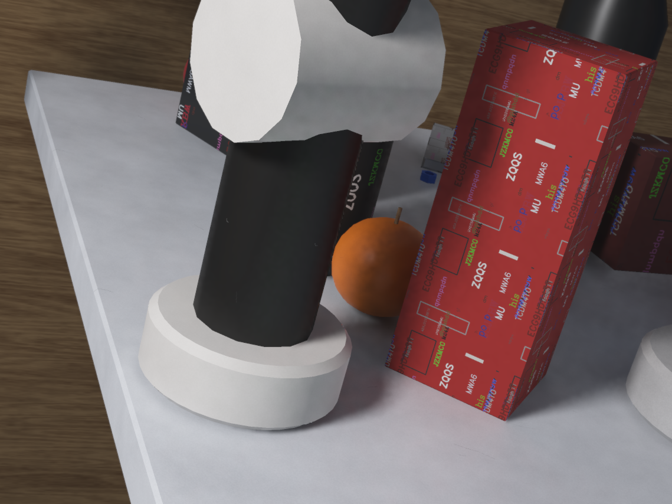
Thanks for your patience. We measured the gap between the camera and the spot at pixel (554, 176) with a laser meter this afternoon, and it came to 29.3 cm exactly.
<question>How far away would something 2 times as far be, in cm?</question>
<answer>Going by the figure you gave, it's 58.6 cm.</answer>
